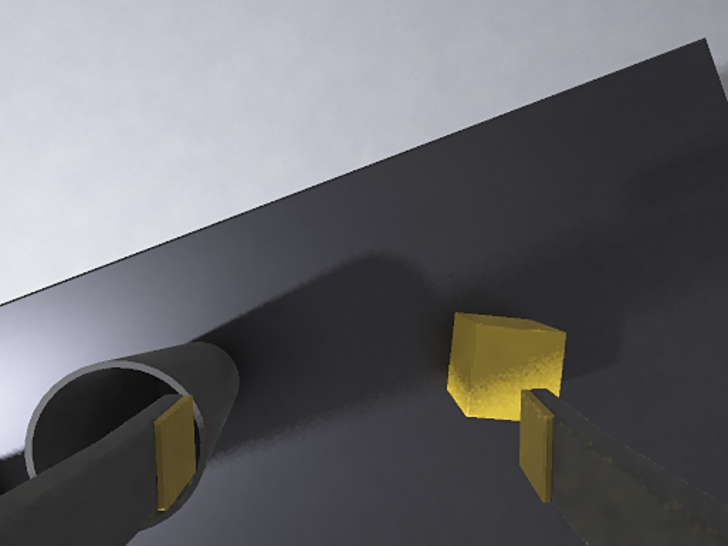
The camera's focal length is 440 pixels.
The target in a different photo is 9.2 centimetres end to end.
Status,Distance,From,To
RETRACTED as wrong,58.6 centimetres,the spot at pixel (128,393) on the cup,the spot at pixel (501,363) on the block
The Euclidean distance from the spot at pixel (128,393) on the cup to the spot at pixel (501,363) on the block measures 22.2 centimetres.
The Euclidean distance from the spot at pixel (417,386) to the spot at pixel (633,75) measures 27.1 centimetres.
